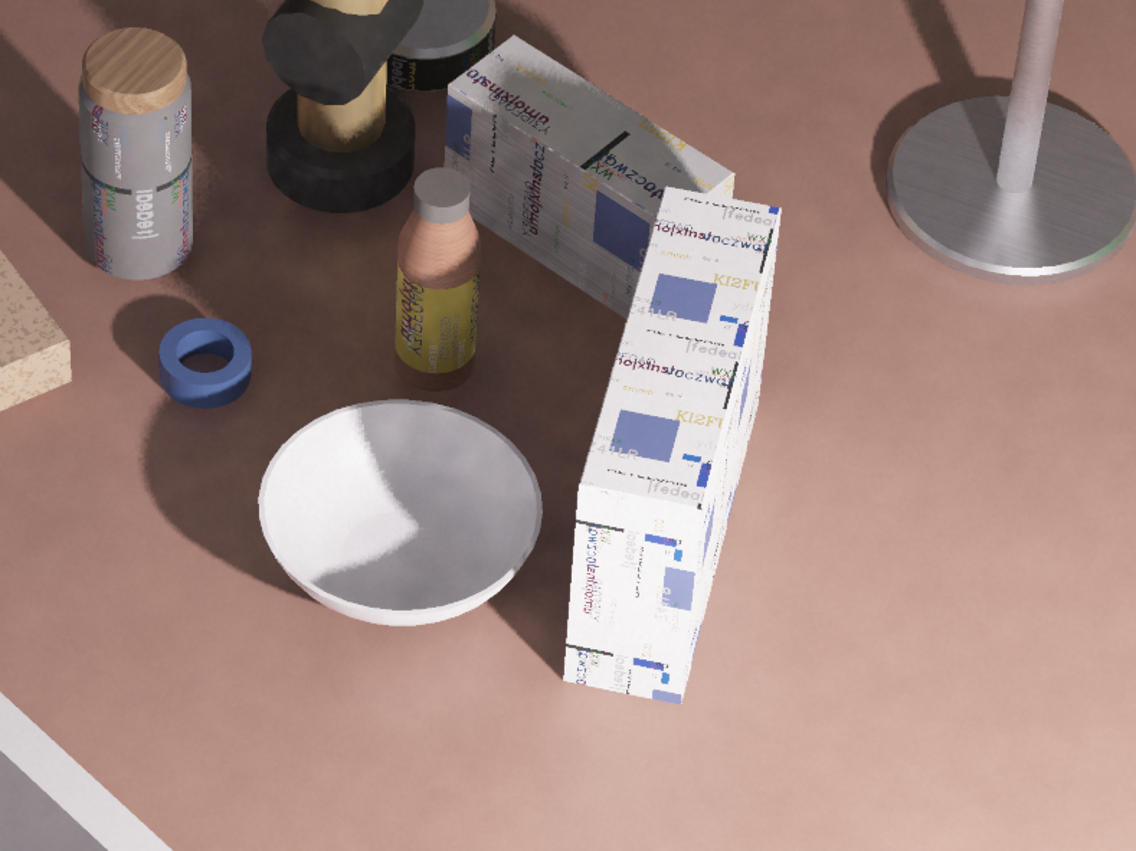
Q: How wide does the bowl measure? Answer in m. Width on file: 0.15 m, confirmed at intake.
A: 0.15
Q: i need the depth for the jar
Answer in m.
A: 2.55
